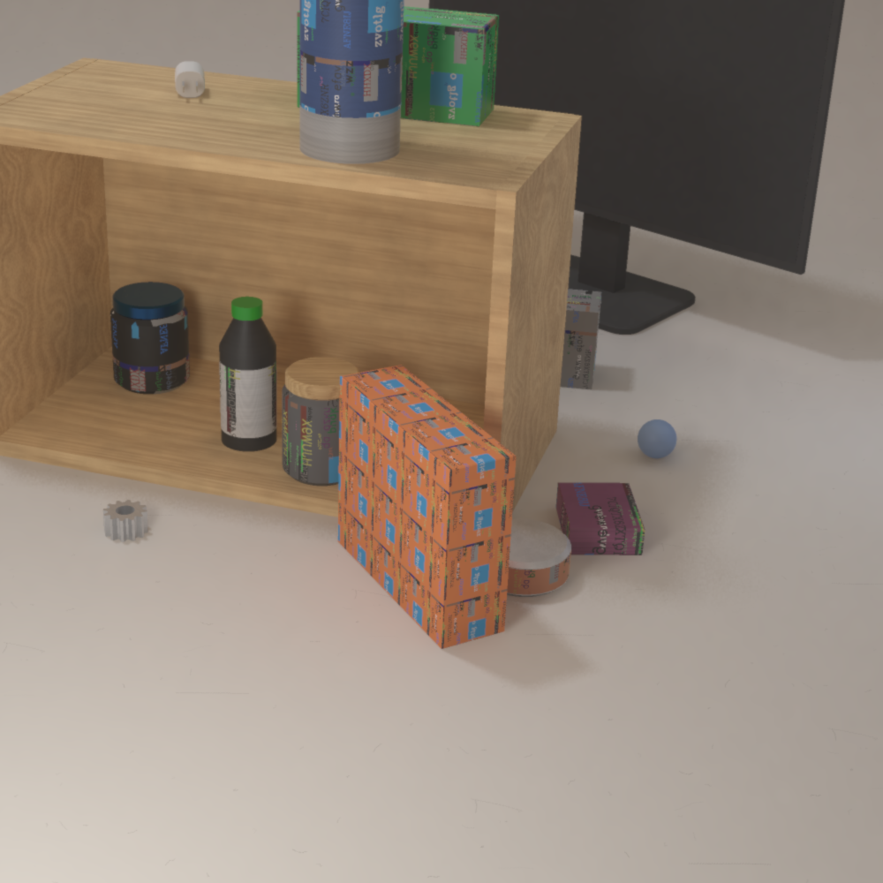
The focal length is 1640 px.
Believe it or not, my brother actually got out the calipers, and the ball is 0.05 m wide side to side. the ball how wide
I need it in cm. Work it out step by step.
Real size: about 5.0 cm (your figure)
No estimate is needed, so the answer is 5.0 cm.
